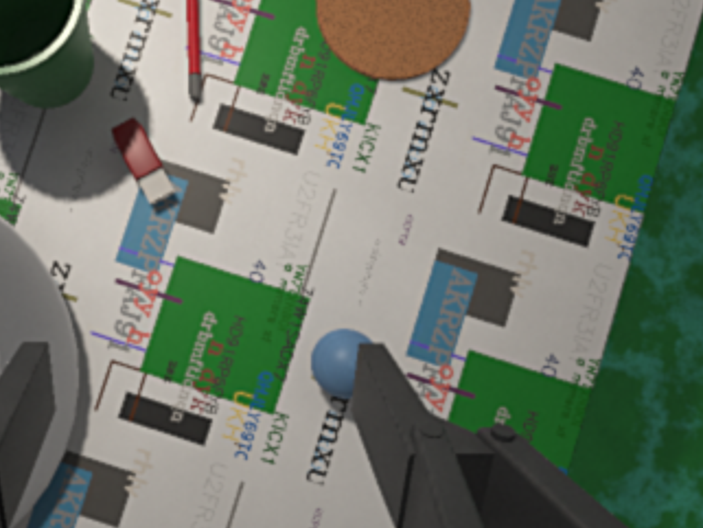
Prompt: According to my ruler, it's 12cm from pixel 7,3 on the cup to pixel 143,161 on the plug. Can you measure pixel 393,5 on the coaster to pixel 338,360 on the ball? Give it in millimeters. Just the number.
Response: 223

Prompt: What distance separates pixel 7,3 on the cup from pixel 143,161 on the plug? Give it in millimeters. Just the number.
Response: 120

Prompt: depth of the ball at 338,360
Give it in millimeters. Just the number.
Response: 344

